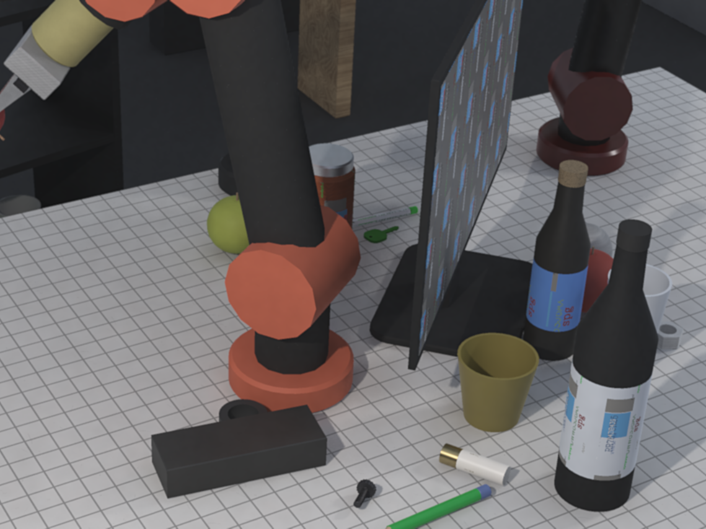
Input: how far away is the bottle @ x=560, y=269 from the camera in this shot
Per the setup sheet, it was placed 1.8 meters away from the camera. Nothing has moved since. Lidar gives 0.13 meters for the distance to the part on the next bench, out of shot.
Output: 1.8 meters
